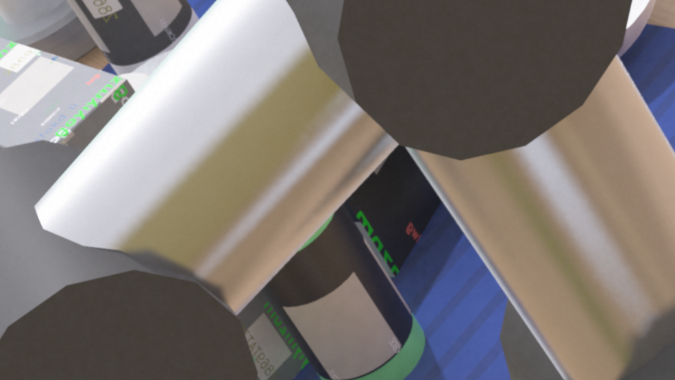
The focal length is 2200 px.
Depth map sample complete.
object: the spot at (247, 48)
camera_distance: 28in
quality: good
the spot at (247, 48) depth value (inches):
28
